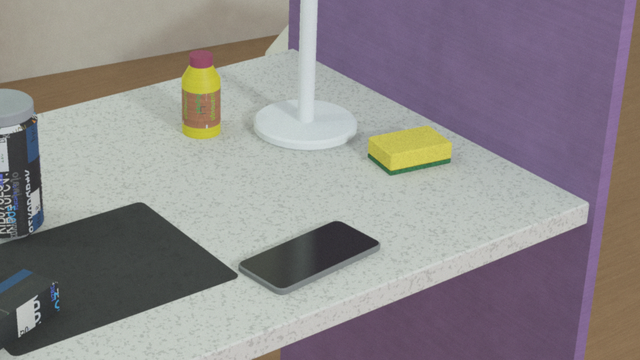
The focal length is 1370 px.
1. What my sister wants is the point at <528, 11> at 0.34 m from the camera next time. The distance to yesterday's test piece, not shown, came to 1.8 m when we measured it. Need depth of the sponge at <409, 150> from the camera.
1.68 m.
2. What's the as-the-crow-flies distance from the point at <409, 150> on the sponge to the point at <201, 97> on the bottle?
0.27 m.
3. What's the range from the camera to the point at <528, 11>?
1.63 m.
